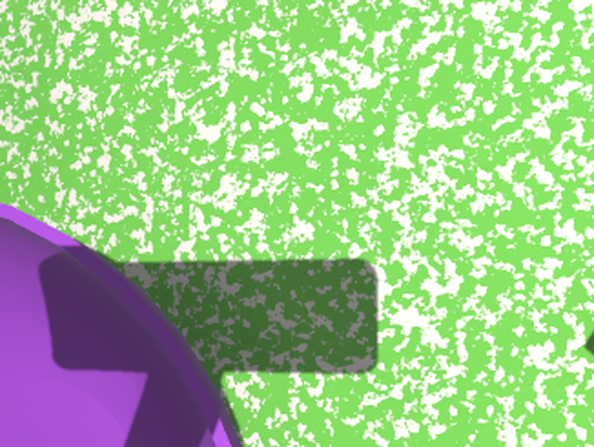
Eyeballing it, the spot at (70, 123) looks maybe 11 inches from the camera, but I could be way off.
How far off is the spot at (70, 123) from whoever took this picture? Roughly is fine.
8 inches
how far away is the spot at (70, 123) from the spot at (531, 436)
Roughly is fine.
7 inches
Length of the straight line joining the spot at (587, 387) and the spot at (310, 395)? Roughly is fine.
3 inches
